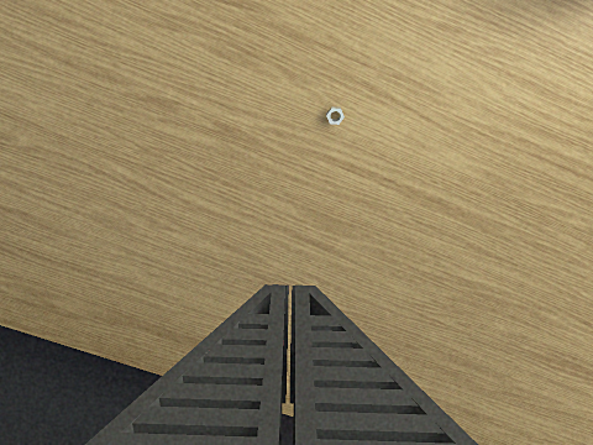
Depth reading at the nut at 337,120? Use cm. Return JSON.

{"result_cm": 36.8}

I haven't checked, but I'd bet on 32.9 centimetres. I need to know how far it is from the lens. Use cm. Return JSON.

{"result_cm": 36.8}

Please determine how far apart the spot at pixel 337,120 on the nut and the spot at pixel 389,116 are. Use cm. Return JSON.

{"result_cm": 4.4}

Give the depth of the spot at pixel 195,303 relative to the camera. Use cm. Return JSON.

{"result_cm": 46}

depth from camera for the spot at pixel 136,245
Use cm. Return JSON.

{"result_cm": 42.8}

